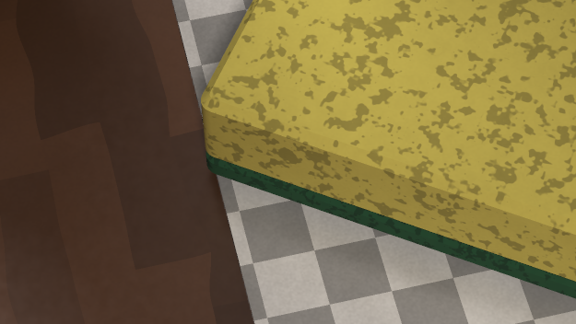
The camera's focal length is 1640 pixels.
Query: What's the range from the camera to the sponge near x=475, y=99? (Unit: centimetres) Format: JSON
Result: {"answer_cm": 34.7}
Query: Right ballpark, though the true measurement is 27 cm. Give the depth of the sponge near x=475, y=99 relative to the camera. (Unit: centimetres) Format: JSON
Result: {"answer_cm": 27}
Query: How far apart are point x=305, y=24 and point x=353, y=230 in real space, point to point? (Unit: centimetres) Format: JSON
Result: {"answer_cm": 3.6}
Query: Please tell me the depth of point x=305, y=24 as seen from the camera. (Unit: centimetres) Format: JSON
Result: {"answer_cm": 27.9}
